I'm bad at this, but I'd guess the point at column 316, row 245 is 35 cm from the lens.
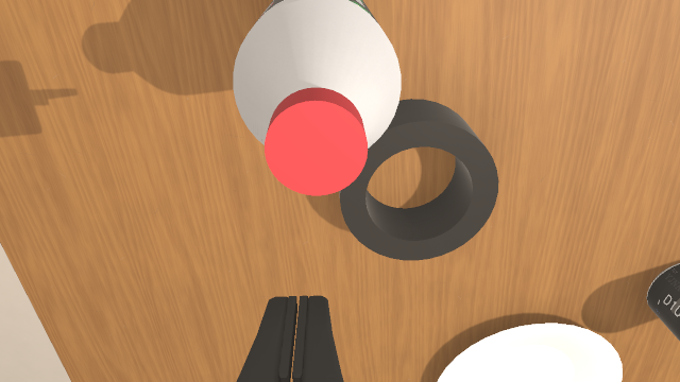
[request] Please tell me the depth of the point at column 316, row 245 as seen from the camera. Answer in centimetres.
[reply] Maybe 40.7 cm.
